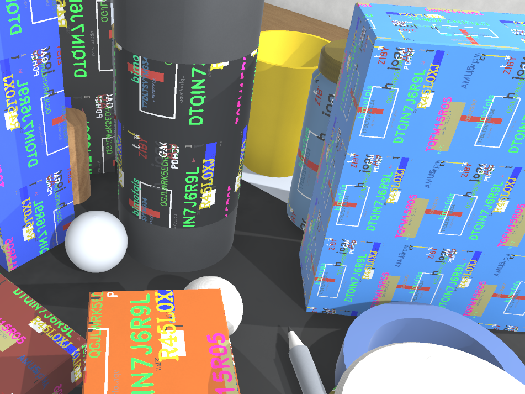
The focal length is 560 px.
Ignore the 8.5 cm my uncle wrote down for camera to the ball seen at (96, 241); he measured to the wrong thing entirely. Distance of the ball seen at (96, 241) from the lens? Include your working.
True size ≈ 4.1 cm
Endpoints: (64, 241), (127, 241)
Size in the image = 127 - 64 = 63 px
Distance = focal length × true size / size in the image = 560 × 4.1 / 63 = 36.4 cm
